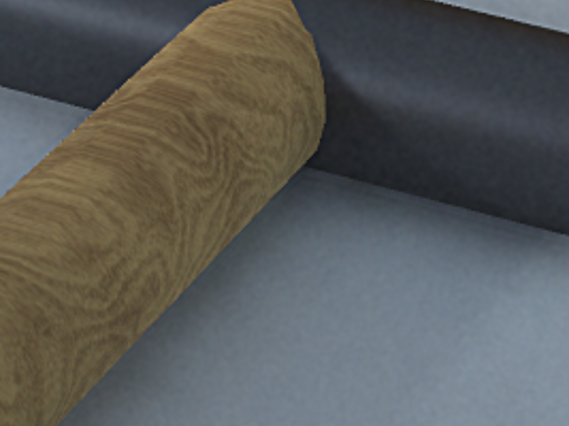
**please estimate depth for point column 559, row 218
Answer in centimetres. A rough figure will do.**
about 50 cm

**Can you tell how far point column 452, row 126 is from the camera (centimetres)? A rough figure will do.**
about 50 cm

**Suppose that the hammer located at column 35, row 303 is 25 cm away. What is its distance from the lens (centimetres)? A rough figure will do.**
25 cm

